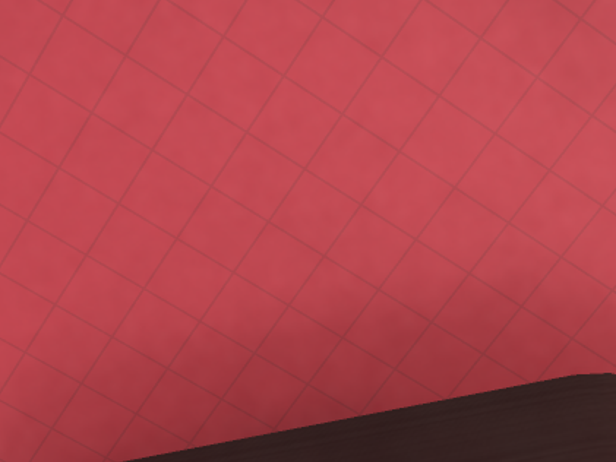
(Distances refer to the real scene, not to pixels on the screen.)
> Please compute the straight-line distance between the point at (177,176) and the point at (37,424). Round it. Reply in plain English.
2 in
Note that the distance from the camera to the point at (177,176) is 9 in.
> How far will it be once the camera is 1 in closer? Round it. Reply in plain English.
It works out to 8 in.
